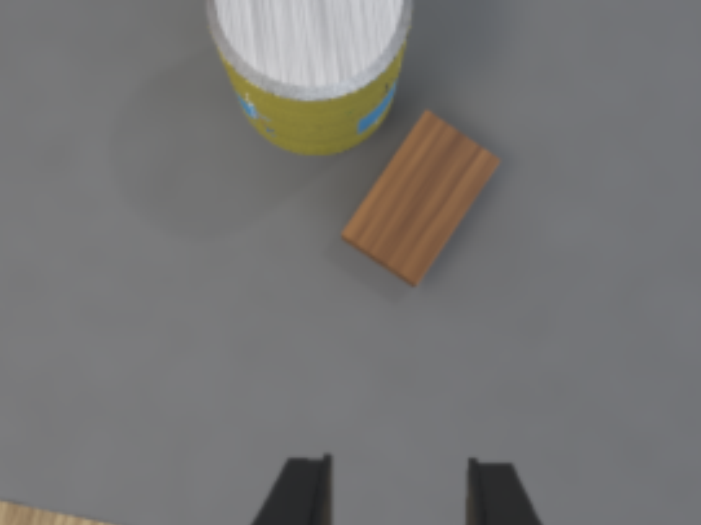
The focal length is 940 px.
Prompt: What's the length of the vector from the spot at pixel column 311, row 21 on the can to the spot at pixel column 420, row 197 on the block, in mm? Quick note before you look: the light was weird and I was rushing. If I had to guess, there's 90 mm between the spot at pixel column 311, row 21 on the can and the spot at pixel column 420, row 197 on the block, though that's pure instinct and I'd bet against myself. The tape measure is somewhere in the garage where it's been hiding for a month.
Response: about 112 mm

